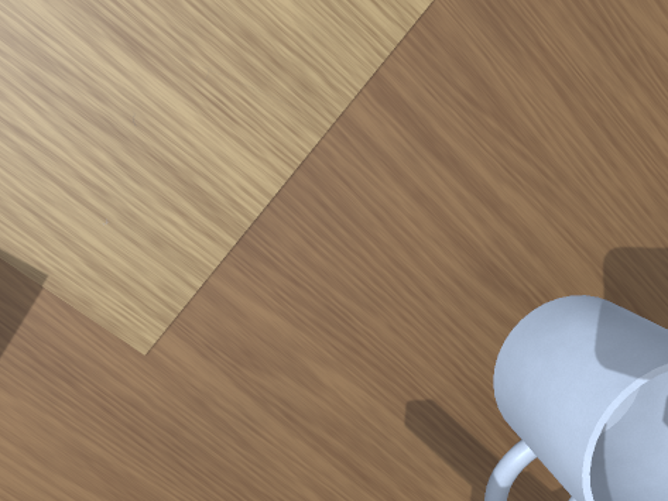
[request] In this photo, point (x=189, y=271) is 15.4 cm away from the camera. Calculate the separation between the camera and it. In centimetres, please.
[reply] 15.4 cm.
